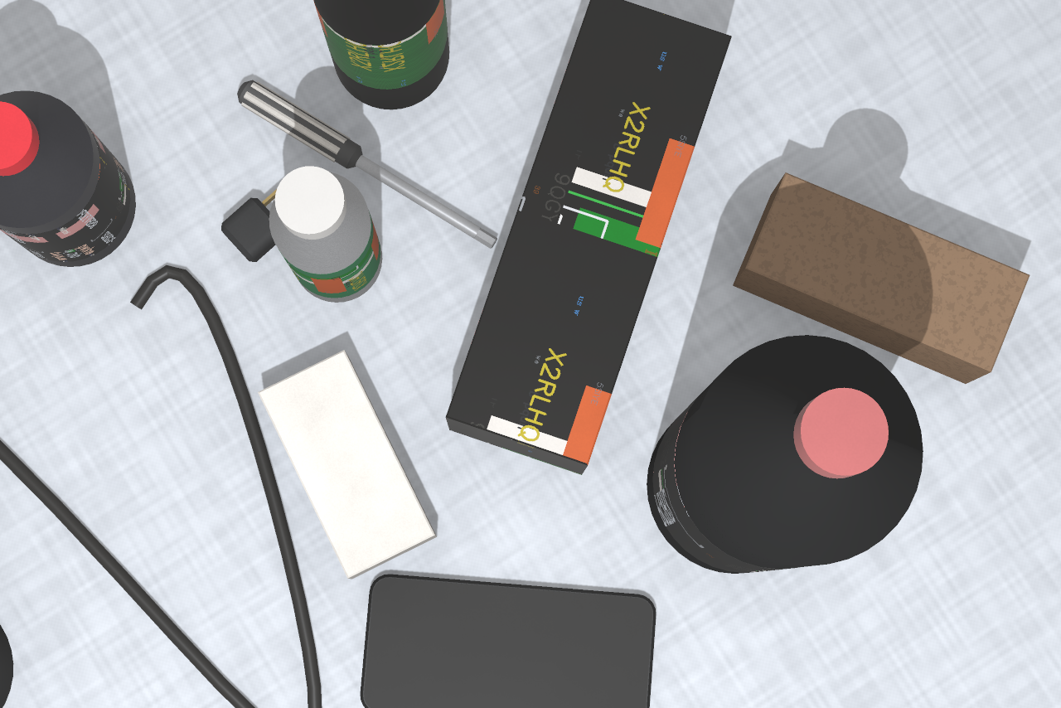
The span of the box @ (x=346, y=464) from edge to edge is 47 mm.
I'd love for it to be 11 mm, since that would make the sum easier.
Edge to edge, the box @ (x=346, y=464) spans 47 mm.
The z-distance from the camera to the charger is 956 mm.
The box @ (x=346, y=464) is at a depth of 930 mm.
